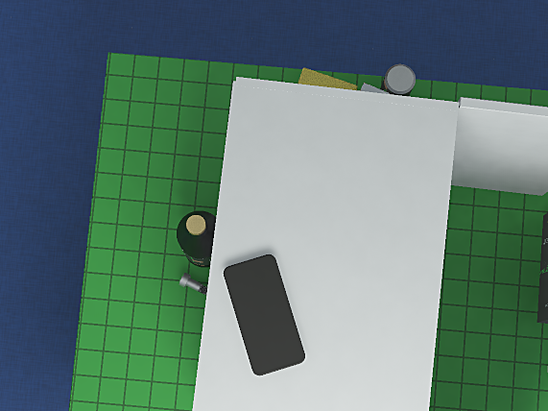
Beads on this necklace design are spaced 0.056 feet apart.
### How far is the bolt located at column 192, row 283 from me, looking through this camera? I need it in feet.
about 7.8 feet

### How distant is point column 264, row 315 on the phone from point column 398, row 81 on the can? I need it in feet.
about 2.3 feet

